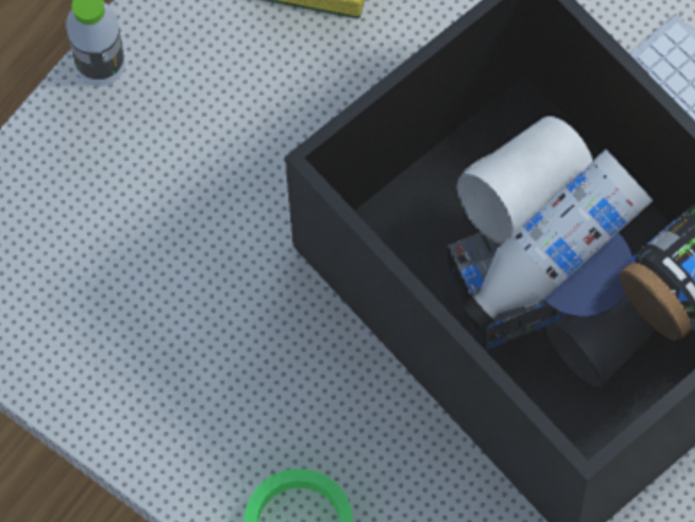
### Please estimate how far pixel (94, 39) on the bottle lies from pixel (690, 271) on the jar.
0.62 m

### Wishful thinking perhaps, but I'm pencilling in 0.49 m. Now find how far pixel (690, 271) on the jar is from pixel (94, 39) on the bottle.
0.62 m

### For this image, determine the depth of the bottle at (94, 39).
2.92 m

